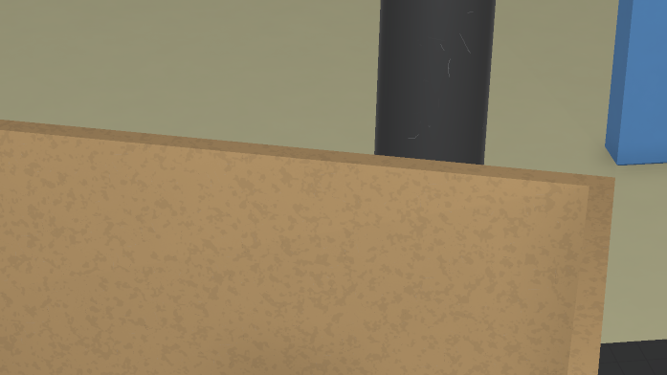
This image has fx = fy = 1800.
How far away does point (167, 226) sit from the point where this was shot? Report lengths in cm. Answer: Looks like 88.3 cm.
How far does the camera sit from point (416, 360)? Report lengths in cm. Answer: Point (416, 360) sits about 89.2 cm away.
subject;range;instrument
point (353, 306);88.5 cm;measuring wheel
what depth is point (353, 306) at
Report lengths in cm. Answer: That's given as 88.5 cm.
